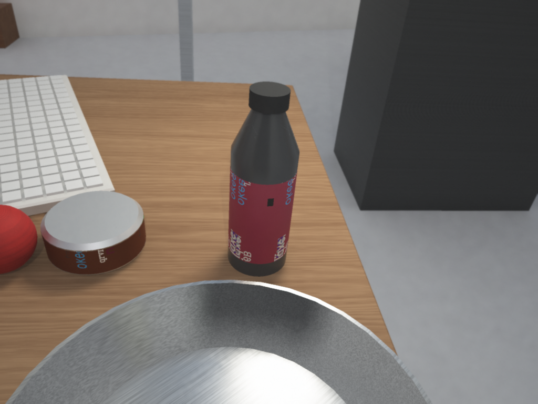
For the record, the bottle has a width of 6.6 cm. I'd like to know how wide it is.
6.6 cm wide.
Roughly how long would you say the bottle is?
21.2 cm.
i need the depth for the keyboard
Depth: 66 cm.
